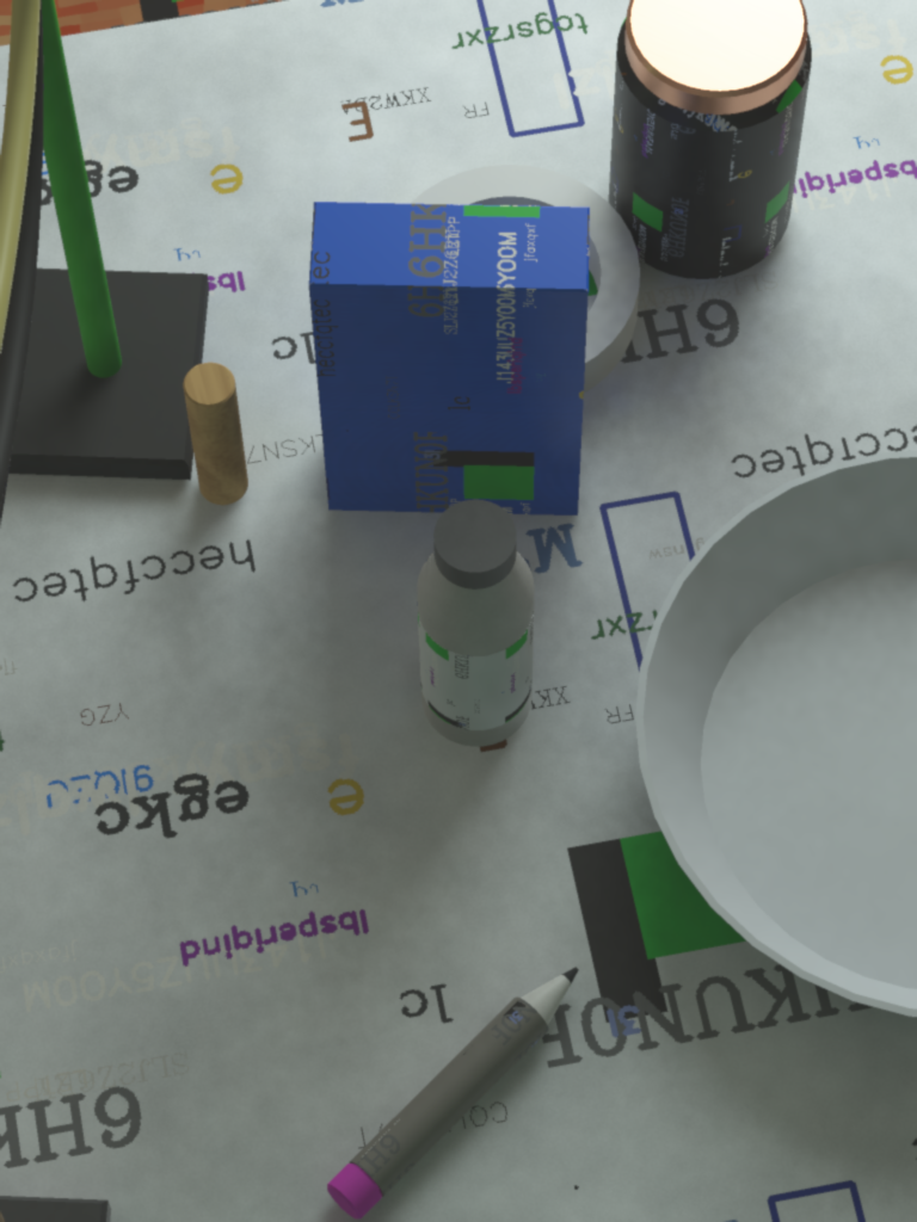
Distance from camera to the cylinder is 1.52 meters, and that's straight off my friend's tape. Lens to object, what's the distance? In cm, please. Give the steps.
Distance from the camera = 152.0 cm (from the question)
No estimate is needed, so the answer is 152.0 cm.
